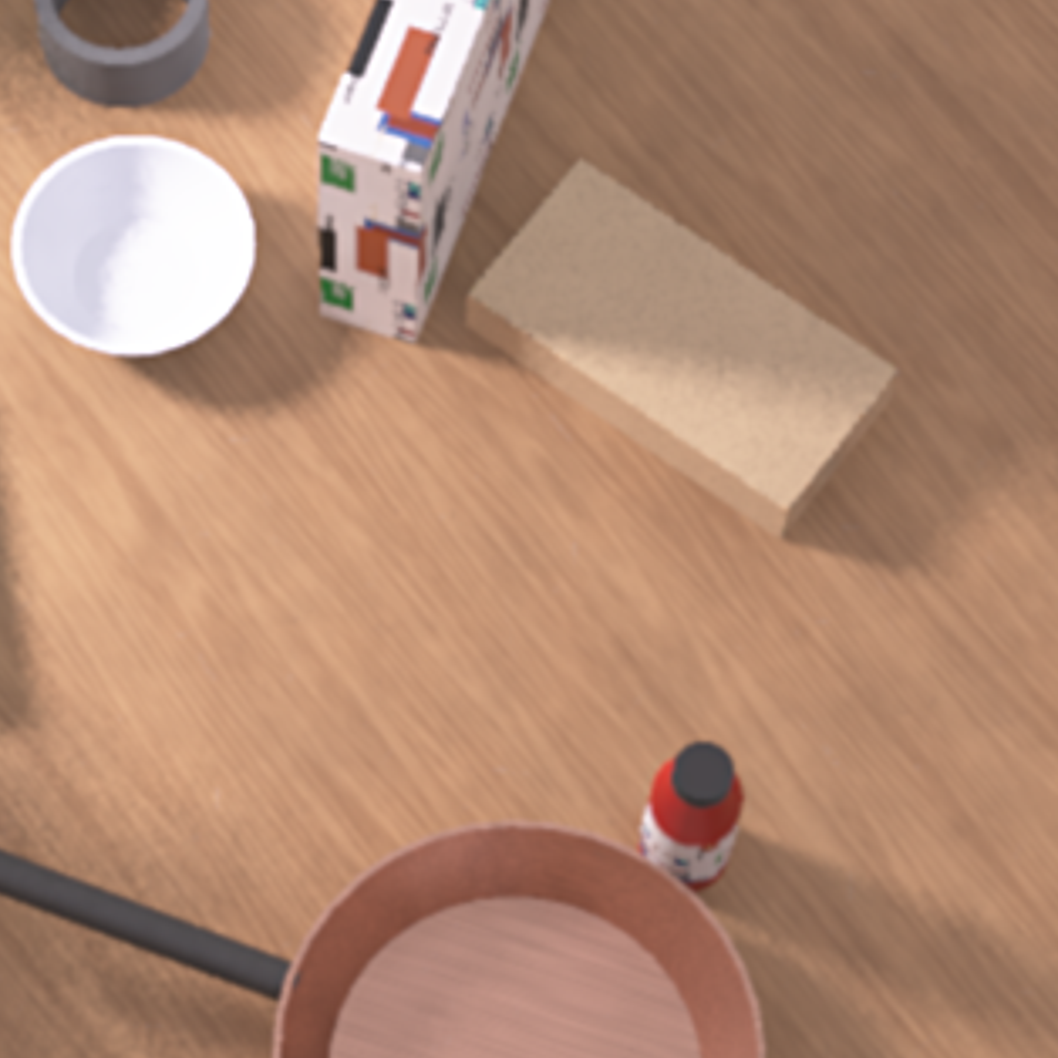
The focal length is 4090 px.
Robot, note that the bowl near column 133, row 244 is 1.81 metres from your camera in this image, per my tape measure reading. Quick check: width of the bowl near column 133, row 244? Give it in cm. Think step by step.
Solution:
Depth ≈ 181.0 cm (as stated)
Opposite edges: (15, 245), (251, 245)
Size in pixels = 251 - 15 = 236 px
Actual size = depth · size in pixels / focal length = 181.0 · 236 / 4090 = 10.4 cm
